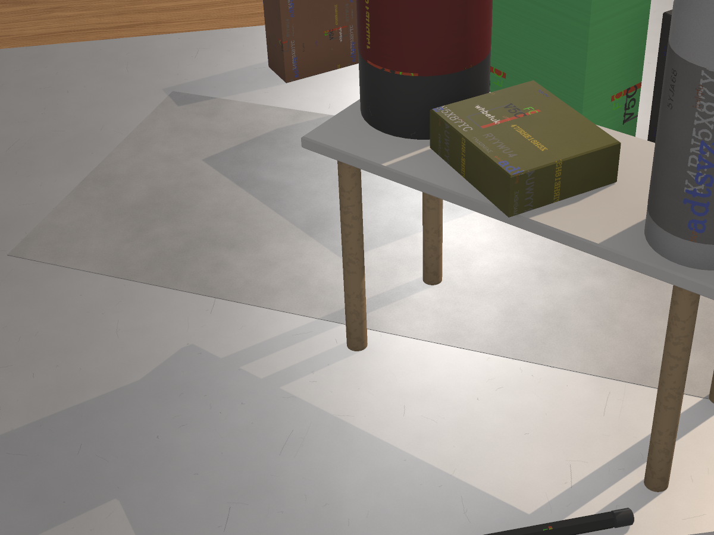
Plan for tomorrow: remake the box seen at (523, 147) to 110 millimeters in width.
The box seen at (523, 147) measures 80 millimeters across.
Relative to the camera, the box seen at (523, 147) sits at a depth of 628 millimeters.
